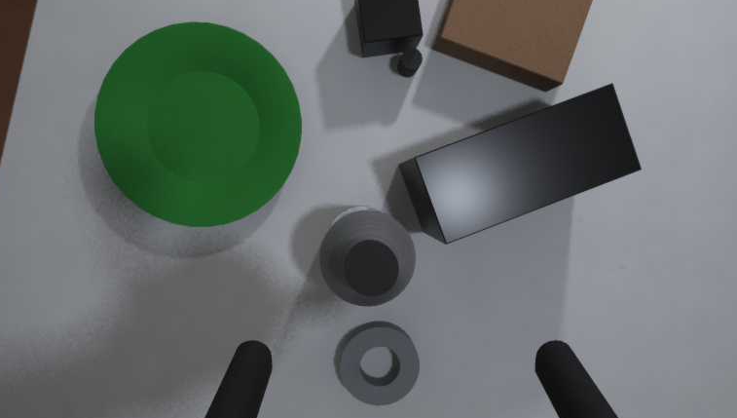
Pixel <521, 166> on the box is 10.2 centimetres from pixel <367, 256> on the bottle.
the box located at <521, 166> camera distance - 27.3 centimetres
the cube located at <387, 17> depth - 30.9 centimetres
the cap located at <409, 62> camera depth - 32.3 centimetres
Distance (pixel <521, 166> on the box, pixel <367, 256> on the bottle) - 10.2 centimetres
